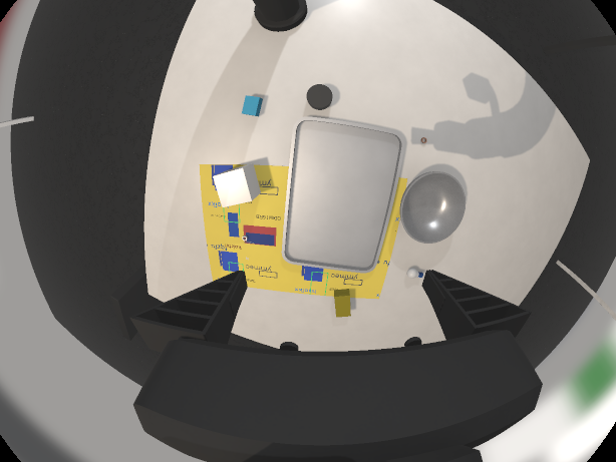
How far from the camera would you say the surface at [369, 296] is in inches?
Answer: 19 inches
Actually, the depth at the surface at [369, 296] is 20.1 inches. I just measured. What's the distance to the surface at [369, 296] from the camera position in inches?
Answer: 20.1 inches
